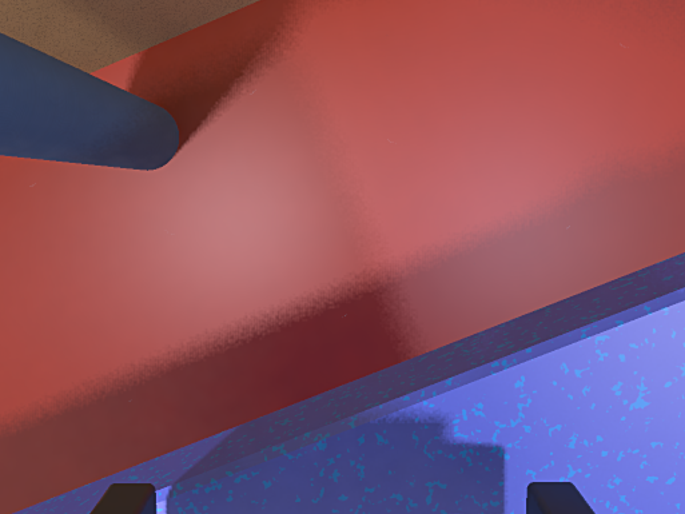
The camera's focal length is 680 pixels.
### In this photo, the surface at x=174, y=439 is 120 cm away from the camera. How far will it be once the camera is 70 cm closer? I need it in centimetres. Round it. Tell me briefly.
It works out to 50 cm.

